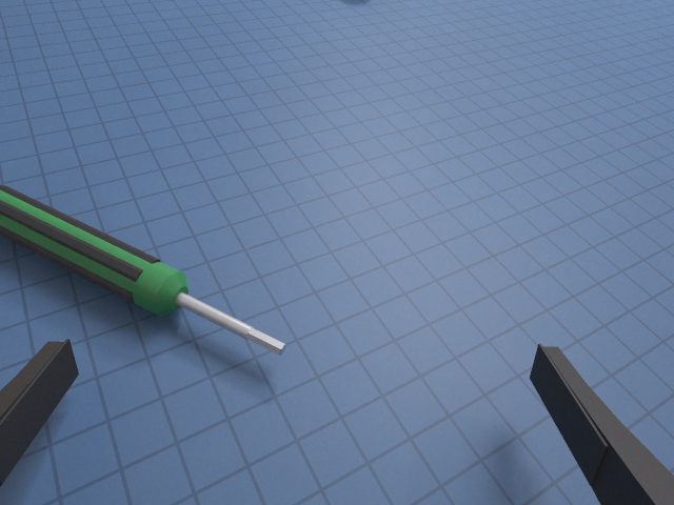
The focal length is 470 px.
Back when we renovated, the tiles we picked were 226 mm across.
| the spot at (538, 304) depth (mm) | 150 |
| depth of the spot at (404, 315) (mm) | 142 |
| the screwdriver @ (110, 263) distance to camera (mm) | 127 |
